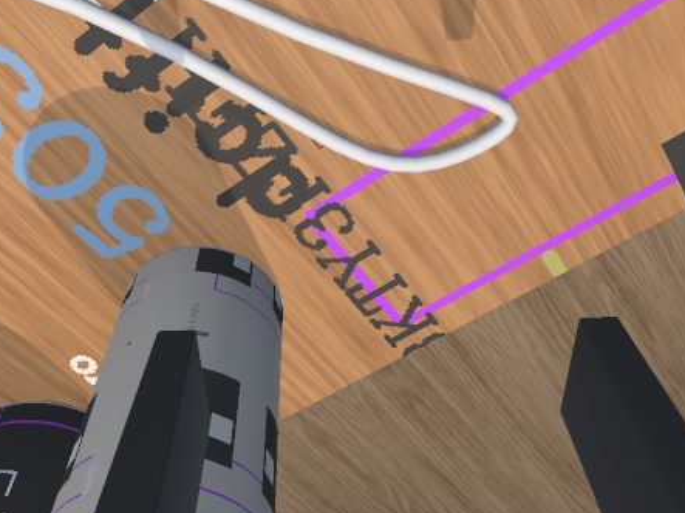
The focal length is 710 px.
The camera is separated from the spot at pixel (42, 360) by 25.6 cm.
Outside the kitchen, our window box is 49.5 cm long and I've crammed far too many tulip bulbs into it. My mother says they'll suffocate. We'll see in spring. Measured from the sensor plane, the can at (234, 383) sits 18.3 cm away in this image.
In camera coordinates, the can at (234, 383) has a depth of 18.3 cm.
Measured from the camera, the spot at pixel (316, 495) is 168.5 cm away.
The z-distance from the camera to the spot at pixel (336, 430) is 156.1 cm.
